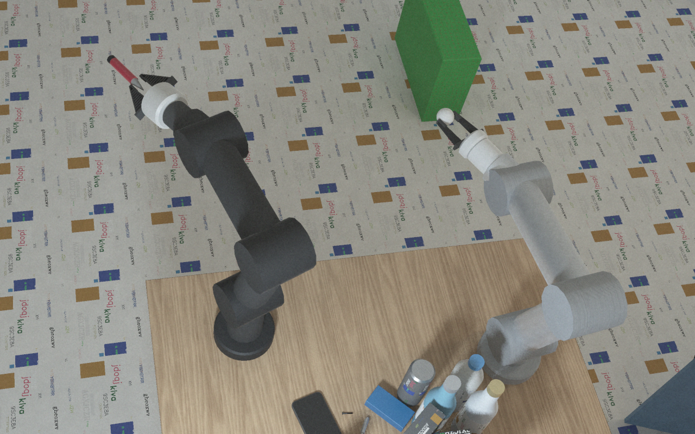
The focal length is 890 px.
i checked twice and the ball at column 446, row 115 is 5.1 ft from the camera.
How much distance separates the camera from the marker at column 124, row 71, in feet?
4.6
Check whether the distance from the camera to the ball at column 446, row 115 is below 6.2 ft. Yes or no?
yes
